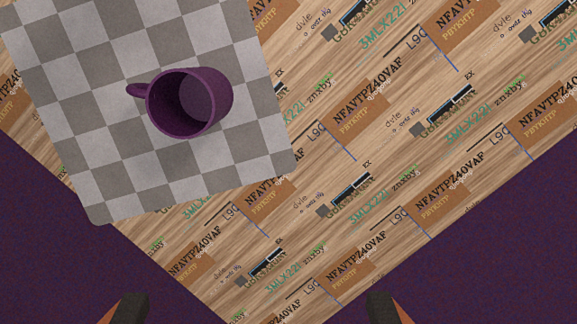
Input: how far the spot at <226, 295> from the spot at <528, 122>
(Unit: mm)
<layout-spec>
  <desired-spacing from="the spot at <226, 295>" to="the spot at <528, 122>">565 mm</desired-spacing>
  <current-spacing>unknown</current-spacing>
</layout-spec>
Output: 468 mm
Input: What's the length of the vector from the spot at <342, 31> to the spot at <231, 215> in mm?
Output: Roughly 279 mm in a straight line.
